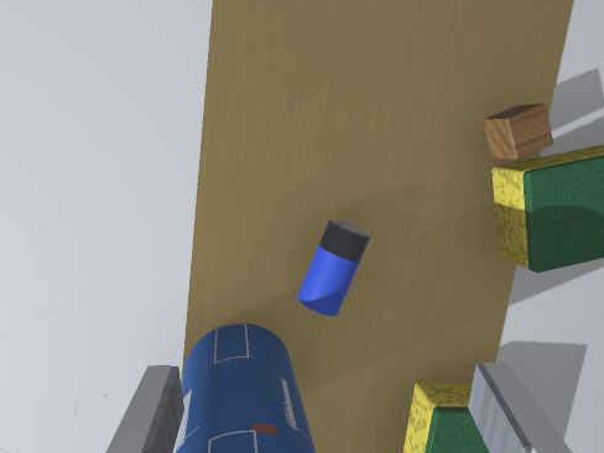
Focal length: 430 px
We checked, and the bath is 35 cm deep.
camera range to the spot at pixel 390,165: 26 cm
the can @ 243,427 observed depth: 17 cm
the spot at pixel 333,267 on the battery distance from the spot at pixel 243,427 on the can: 10 cm
